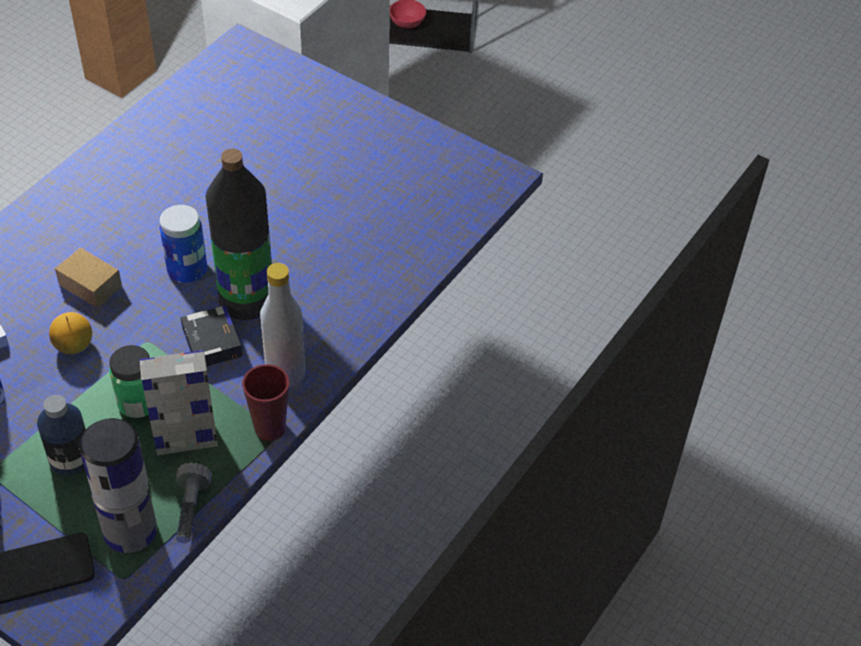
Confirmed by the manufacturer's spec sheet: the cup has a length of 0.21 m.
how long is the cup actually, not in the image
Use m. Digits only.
0.21
